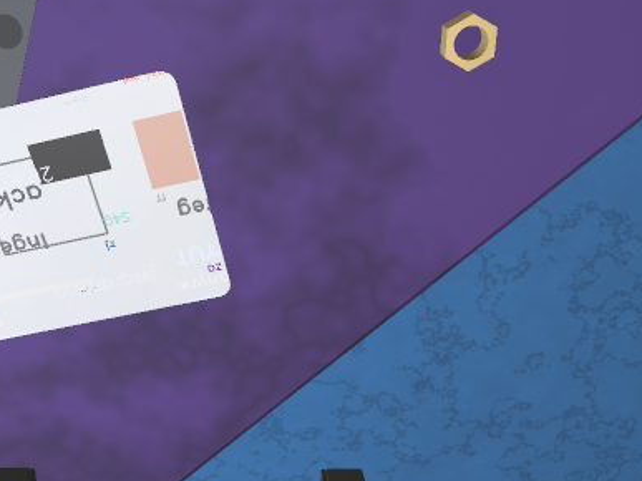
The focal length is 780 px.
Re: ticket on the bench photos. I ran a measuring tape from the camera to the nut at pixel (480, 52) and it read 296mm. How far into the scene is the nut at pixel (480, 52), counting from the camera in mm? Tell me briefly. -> 296mm from the camera.
